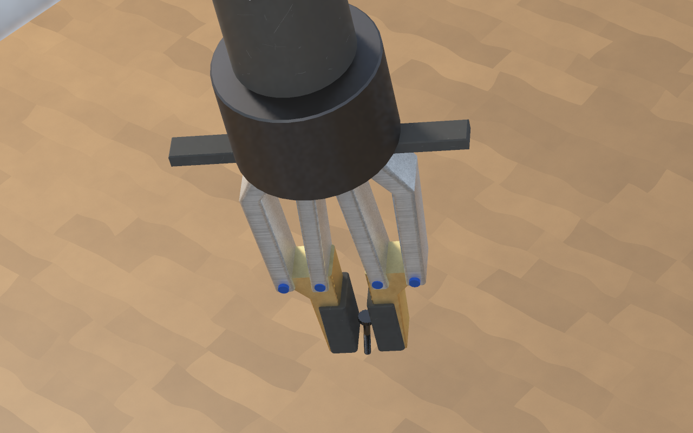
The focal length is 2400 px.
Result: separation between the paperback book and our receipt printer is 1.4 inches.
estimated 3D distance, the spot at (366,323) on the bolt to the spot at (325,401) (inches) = 41.4
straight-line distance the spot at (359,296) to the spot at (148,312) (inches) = 7.5
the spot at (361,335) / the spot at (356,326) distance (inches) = 42.9
